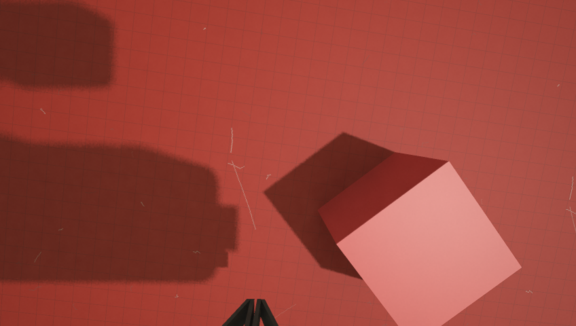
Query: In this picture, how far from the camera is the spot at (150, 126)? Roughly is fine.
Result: around 15 cm
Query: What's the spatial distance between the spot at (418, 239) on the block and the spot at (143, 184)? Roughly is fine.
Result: around 13 cm
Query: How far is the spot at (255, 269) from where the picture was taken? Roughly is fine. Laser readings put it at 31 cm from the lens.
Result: 31 cm
